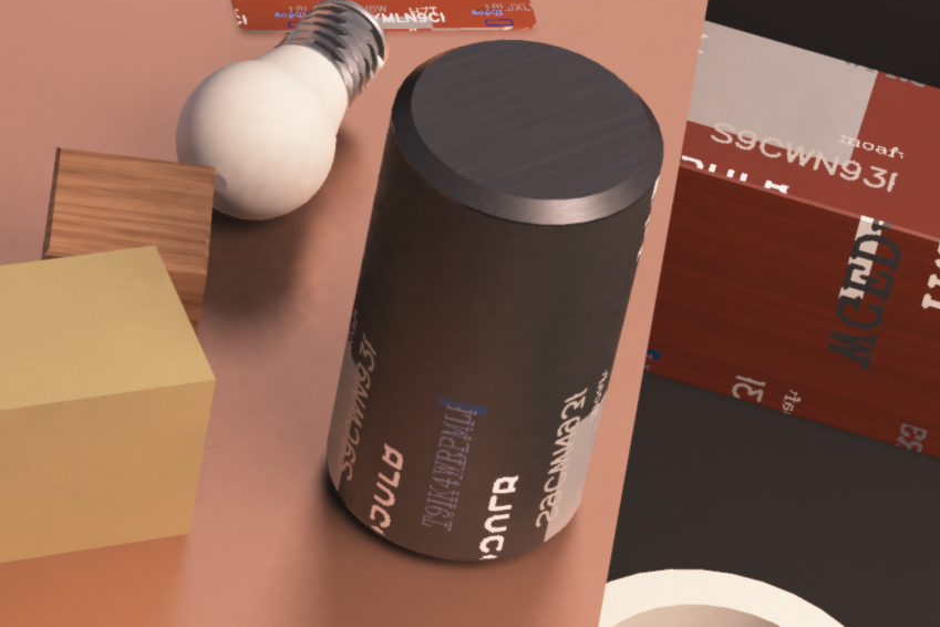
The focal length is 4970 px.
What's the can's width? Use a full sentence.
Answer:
The true width of the can is 6.5 centimetres.
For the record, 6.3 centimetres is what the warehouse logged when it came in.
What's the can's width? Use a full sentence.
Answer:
Measured across, the can comes to 6.3 centimetres.
